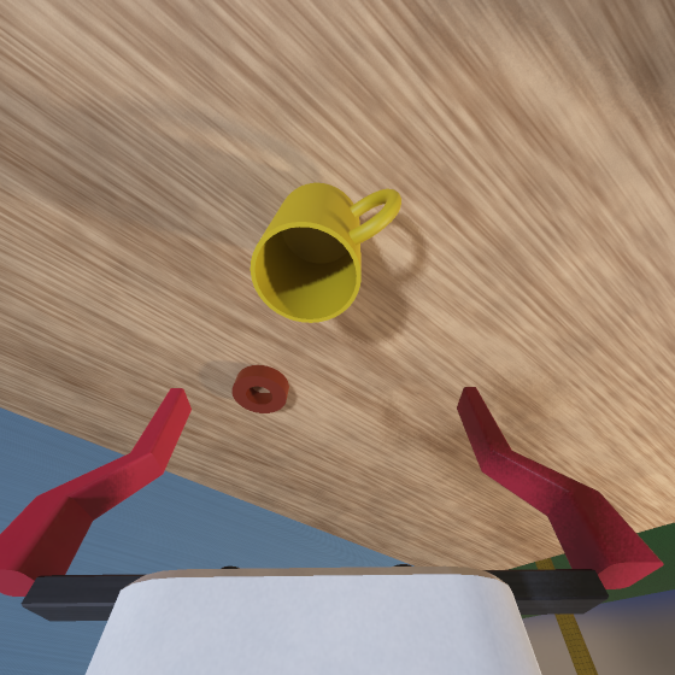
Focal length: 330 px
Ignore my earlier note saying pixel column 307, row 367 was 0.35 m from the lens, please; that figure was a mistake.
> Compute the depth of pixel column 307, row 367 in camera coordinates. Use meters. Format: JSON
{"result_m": 0.39}
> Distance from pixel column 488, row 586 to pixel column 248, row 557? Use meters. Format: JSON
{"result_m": 0.61}
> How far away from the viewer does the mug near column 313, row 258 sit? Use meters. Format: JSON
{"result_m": 0.3}
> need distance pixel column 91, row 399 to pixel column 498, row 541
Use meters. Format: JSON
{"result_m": 0.76}
